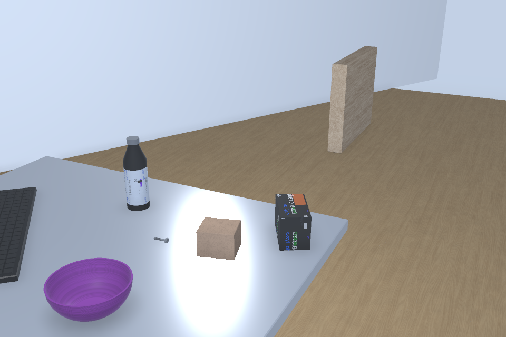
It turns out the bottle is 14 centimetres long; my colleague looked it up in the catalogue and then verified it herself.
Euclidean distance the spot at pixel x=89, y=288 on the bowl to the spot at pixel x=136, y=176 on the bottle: 26.5 centimetres.
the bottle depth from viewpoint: 96.8 centimetres.
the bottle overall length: 14 centimetres.
